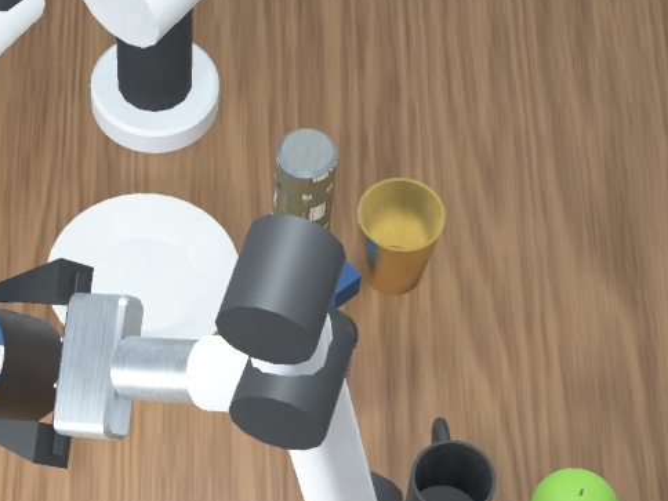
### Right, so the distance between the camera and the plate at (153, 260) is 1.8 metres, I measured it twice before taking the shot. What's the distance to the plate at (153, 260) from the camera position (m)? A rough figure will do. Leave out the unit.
1.8

